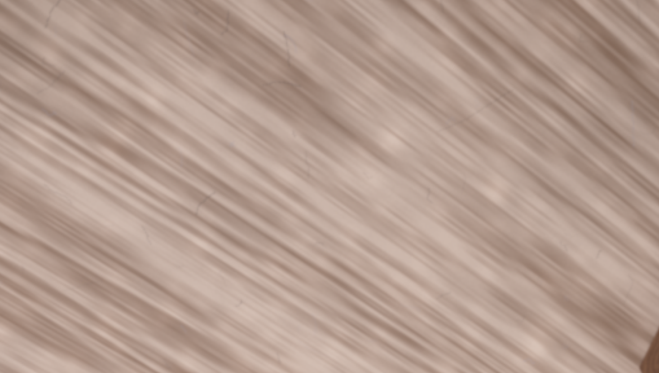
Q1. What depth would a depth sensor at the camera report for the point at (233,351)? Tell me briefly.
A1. It's about 29.4 cm away.

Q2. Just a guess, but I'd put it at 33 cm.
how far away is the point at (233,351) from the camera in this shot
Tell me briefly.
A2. 29.4 cm or so.

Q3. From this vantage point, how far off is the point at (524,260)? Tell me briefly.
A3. 27.5 cm or so.

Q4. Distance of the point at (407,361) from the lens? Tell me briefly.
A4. It's about 29.4 cm away.

